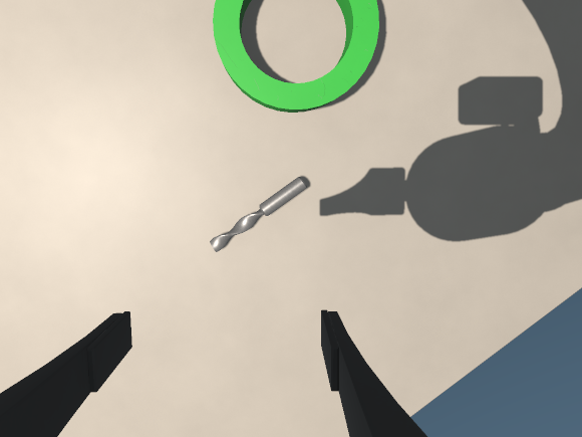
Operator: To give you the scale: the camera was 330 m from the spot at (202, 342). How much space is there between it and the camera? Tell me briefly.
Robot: Roughly 329 mm. The 330 m figure must have the wrong number or unit.
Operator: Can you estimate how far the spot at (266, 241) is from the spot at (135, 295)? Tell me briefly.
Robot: I'd say 111 mm.
